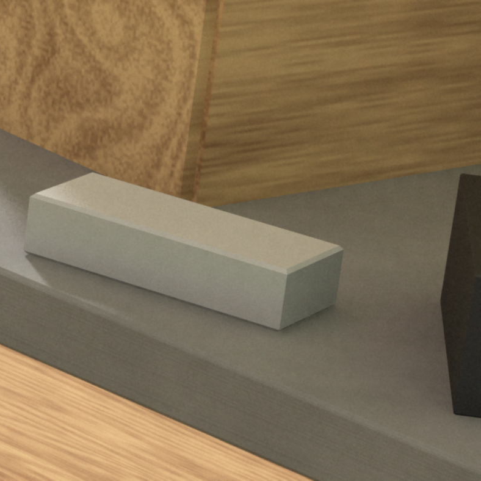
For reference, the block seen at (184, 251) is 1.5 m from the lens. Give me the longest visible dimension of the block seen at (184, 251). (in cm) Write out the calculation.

Depth ≈ 150.0 cm (given)
Endpoints: (28, 205), (336, 297)
Apparent size = √((336 - 28)² + (297 - 205)²) = 321 px
Focal length ≈ 3670 px
True size = depth · apparent size / focal length = 150.0 · 321 / 3670 = 13.1 cm
